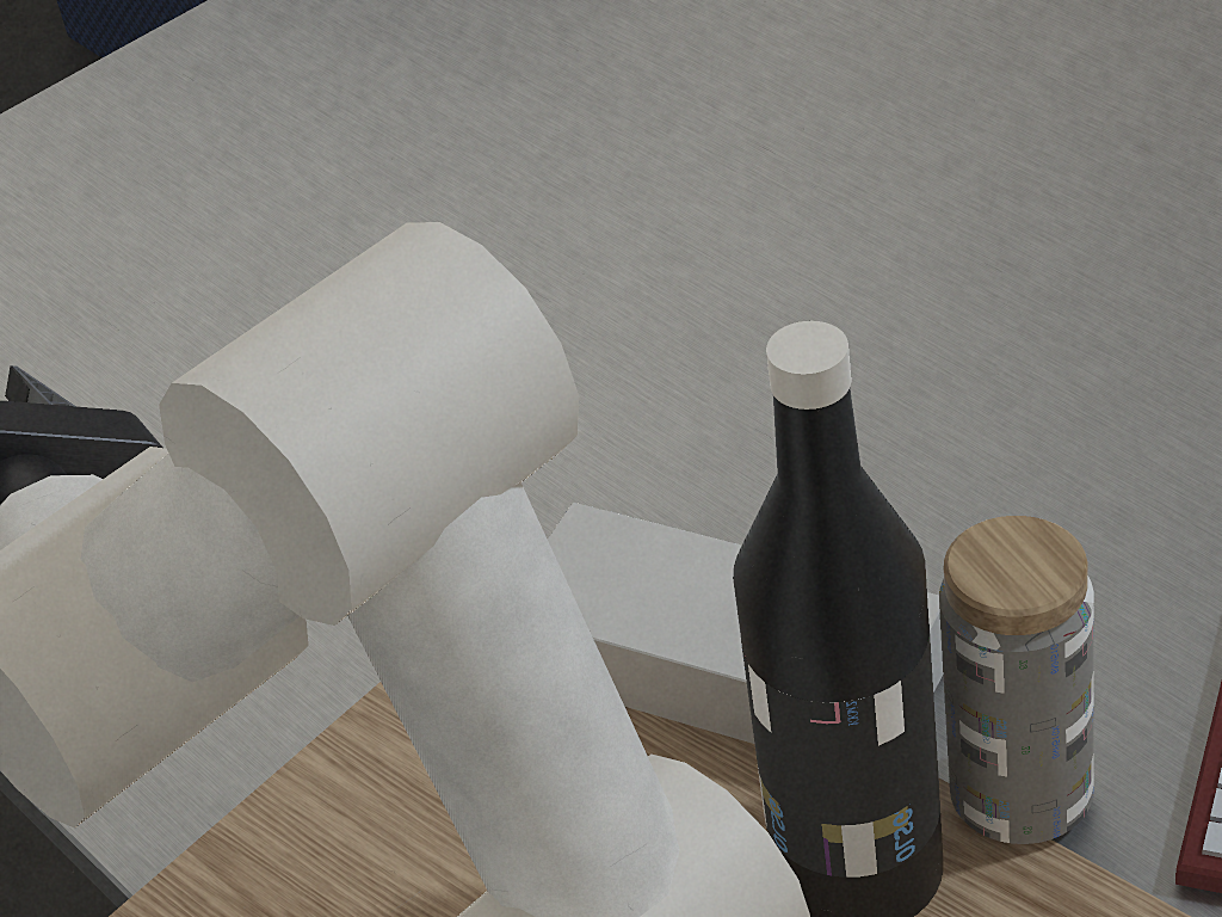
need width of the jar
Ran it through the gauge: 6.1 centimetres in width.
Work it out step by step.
Physical size ~ 6.1 cm, as given
No estimate is needed, so the answer is 6.1 cm.
